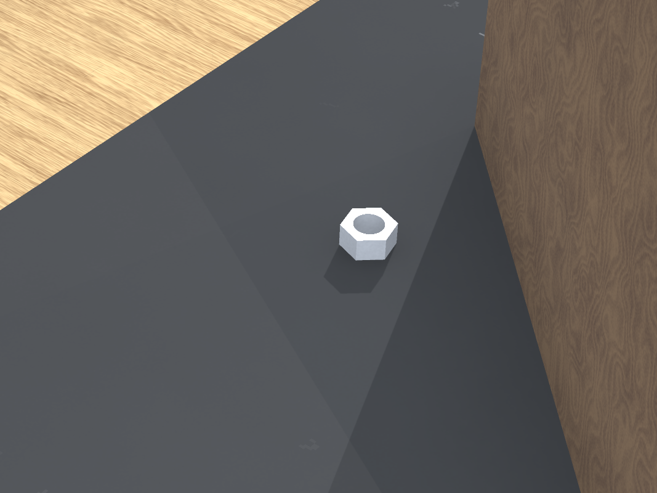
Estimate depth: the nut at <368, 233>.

0.449 m.

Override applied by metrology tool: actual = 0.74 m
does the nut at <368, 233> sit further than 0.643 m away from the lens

Yes.

